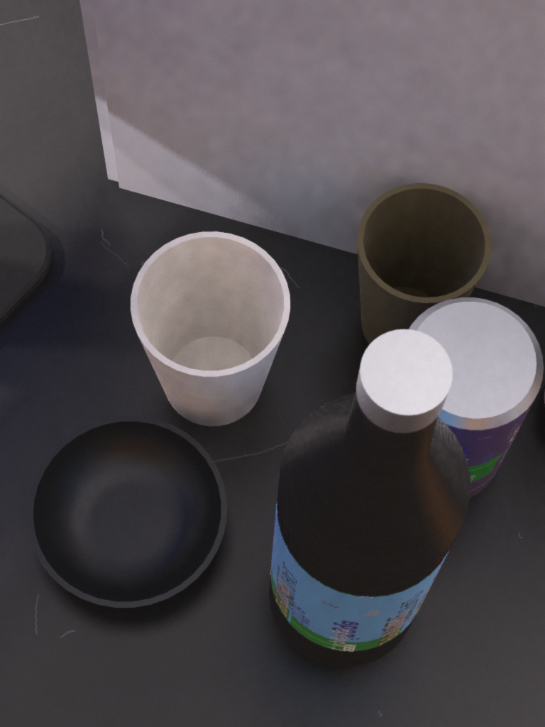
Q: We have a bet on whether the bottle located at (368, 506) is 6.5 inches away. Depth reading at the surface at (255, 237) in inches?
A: Approx. 32.7 inches.
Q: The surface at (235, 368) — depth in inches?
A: Approx. 27.3 inches.
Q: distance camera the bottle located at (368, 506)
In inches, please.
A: Approx. 21.3 inches.
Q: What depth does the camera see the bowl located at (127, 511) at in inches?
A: Approx. 30.1 inches.
